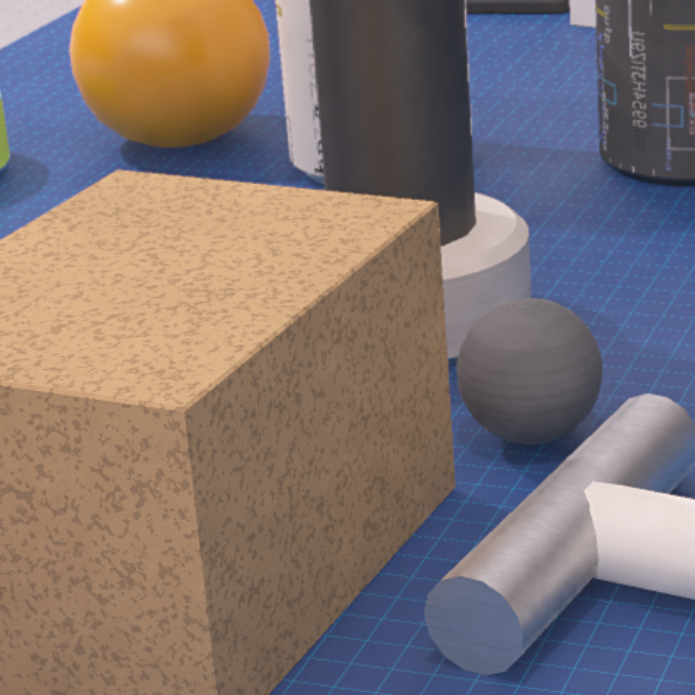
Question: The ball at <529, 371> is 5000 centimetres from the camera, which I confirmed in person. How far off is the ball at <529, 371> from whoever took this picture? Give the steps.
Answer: 5000 centimetres can't be right, so I'll go by the picture.
Physical size ≈ 4.1 cm
Opposite edges: (458, 371), (601, 371)
Apparent size = 601 - 458 = 143 px
Focal length ≈ 2150 px
Distance from the camera = focal length · physical size / apparent size = 2150 · 4.1 / 143 = 61.6 cm
